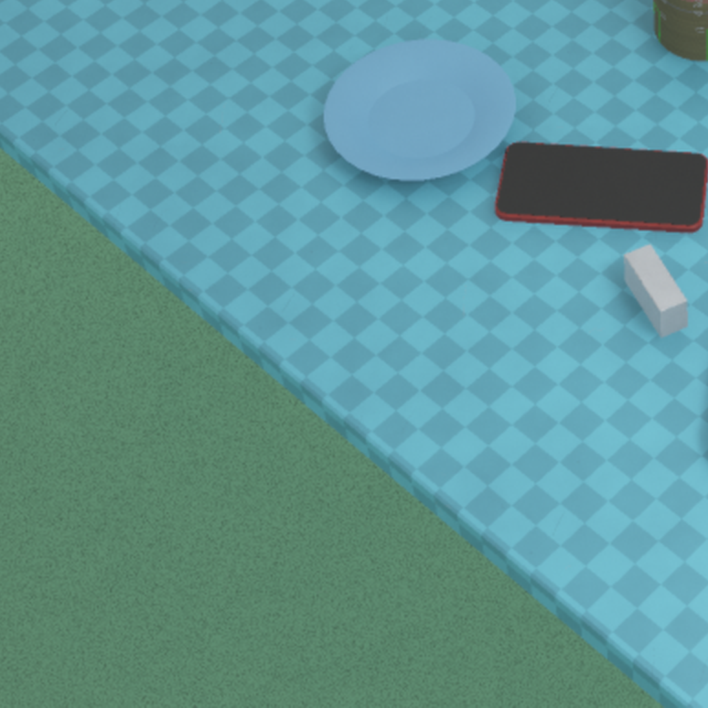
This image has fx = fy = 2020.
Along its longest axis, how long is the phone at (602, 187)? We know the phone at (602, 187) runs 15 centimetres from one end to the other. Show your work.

Real span = 15.0 cm (from the question)
So the length is 15.0 cm.
